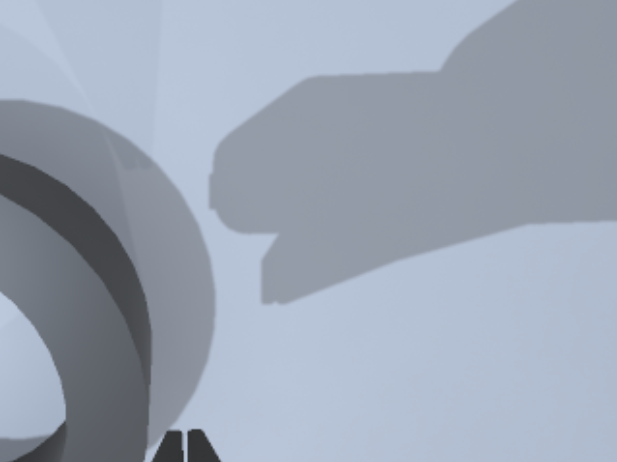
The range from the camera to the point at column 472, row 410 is 22.6 cm.
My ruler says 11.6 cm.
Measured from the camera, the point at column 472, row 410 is 11.6 cm away.
